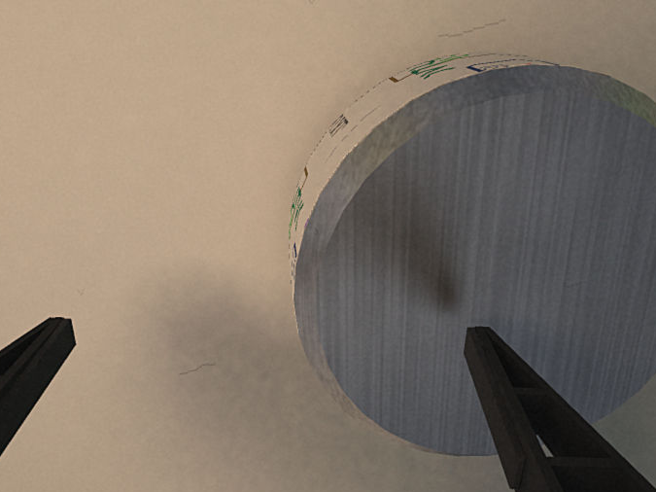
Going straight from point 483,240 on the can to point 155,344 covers 9cm.
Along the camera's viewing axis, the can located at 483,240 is 11cm out.
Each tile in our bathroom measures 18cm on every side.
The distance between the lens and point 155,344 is 15cm.
